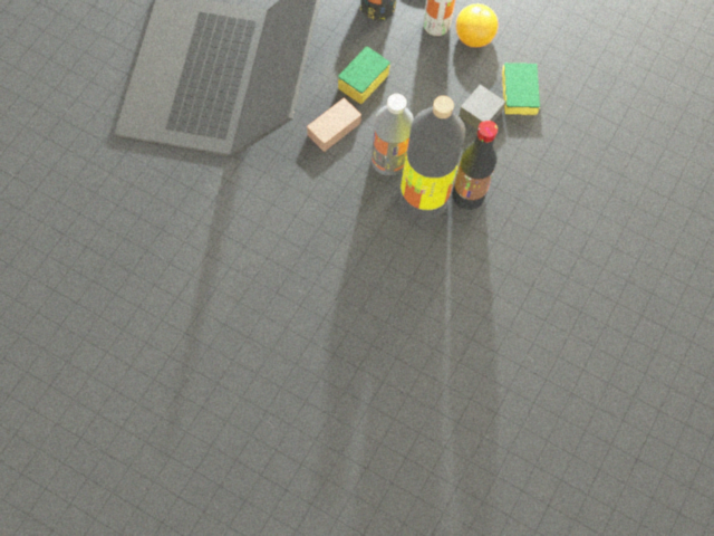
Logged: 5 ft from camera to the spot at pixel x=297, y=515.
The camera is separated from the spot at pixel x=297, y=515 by 5 ft.
